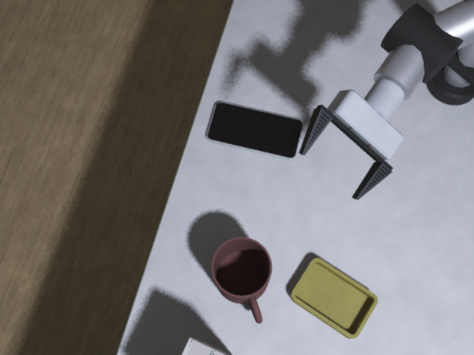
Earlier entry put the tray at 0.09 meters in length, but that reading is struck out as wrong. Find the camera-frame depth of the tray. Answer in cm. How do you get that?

Physical size ~ 11.6 cm
Edge pixels: (301, 277), (367, 320)
Size in the image = sqrt((367 - 301)**2 + (320 - 277)**2) = 79 px
Focal length ~ 540 px
Depth = focal length * physical size / size in the image = 540 * 11.6 / 79 = 79.3 cm
